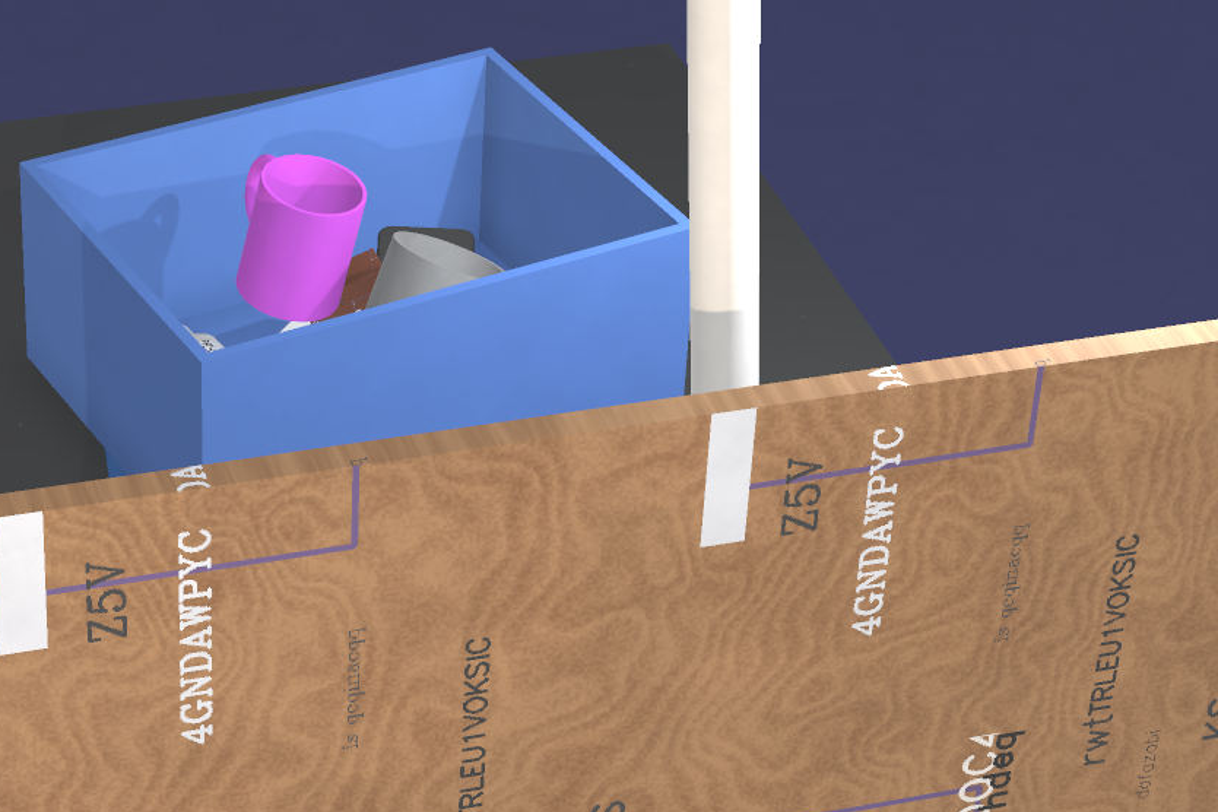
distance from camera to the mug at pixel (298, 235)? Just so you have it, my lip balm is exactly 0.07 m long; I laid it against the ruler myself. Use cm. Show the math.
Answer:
True span: about 12.2 cm
Edges: (274, 316), (314, 157)
Apparent span = sqrt((314 - 274)^2 + (316 - 157)^2) = 164 px
Focal length: about 3830 px
Distance from the camera = focal length * true span / apparent span = 3830 * 12.2 / 164 = 284.9 cm
